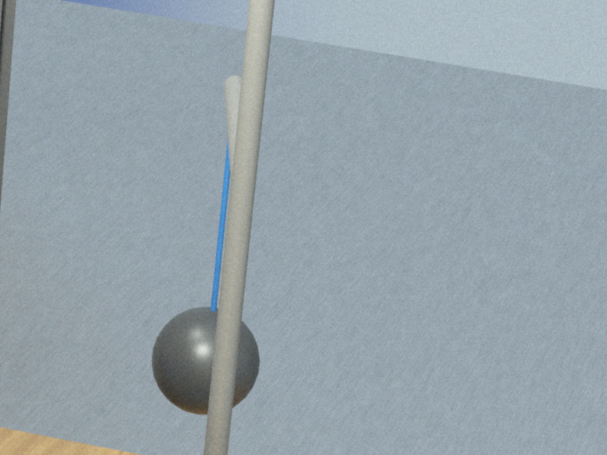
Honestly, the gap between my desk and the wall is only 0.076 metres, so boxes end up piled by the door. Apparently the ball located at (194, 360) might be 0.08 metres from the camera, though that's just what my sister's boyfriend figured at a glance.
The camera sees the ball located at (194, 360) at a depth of 1.47 metres.
